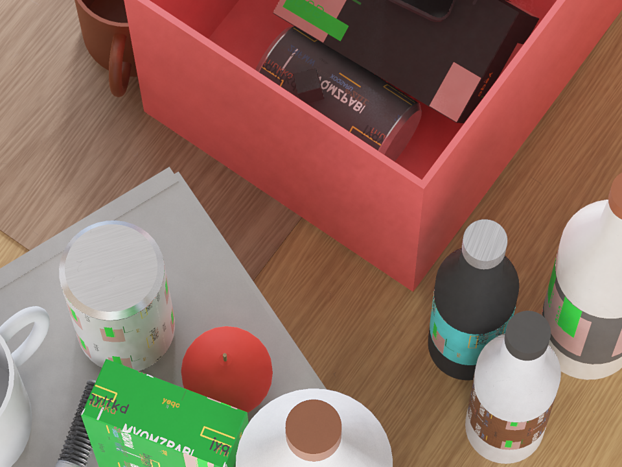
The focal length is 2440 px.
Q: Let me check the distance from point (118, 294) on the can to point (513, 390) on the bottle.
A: Around 1 ft.
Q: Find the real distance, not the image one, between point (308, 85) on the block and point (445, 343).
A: Estimated: 0.7 ft.
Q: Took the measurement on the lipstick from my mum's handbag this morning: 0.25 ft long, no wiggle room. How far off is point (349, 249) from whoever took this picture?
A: I'd estimate 6.2 ft.
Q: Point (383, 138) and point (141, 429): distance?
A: About 1.6 ft apart.
